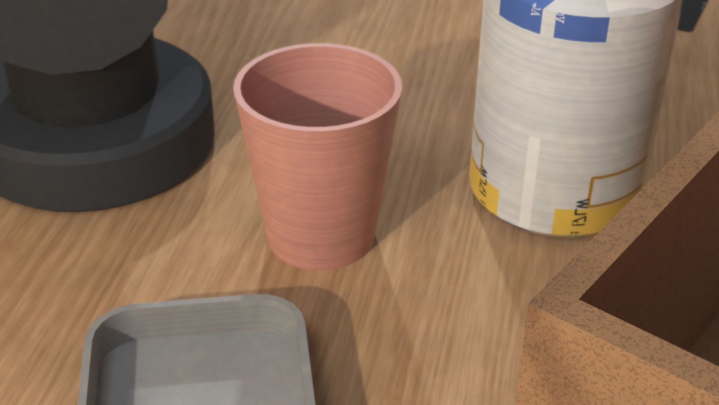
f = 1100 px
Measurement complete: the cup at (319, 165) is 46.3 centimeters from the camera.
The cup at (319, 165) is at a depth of 46.3 centimeters.
